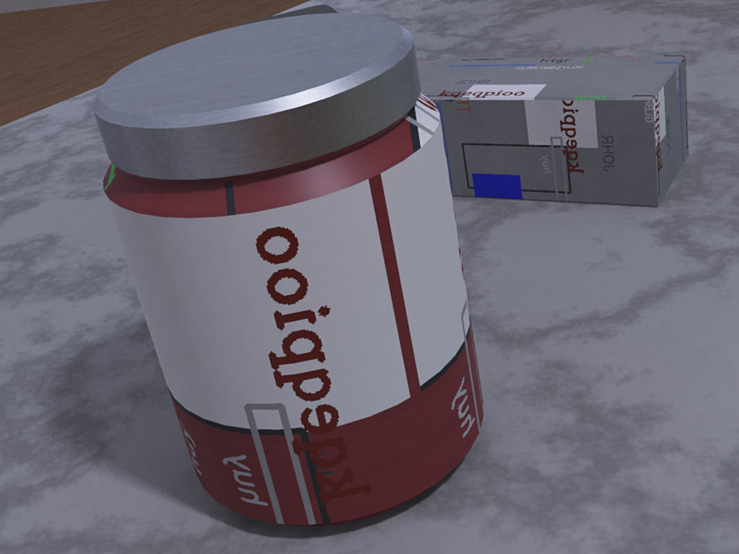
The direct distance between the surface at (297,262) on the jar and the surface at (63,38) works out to 400.1 centimeters.
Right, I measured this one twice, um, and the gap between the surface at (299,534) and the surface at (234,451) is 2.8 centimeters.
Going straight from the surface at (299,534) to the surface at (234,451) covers 2.8 centimeters.
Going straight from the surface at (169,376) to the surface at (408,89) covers 8.6 centimeters.
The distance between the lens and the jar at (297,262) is 20.2 centimeters.
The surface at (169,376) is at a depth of 23.5 centimeters.
